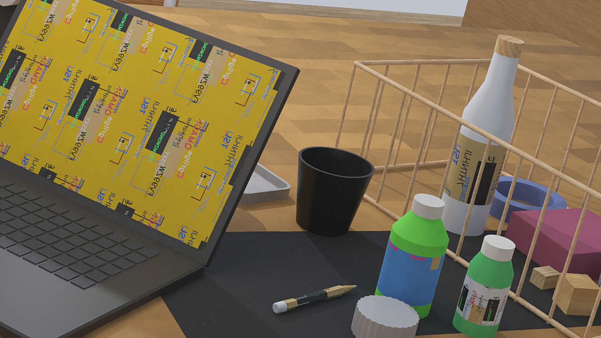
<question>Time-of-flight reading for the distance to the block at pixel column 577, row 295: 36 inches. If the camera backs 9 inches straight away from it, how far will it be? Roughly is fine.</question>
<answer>45 inches</answer>
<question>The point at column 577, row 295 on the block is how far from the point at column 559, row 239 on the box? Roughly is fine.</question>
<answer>3 inches</answer>
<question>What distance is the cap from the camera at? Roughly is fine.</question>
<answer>32 inches</answer>
